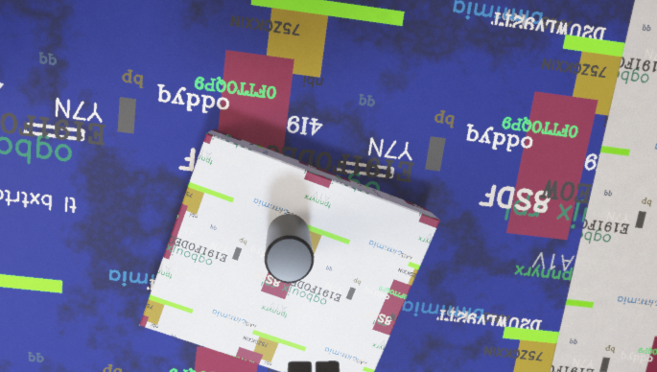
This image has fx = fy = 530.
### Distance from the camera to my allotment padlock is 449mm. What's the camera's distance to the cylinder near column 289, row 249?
roughly 245mm

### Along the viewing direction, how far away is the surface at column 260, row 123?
roughly 311mm

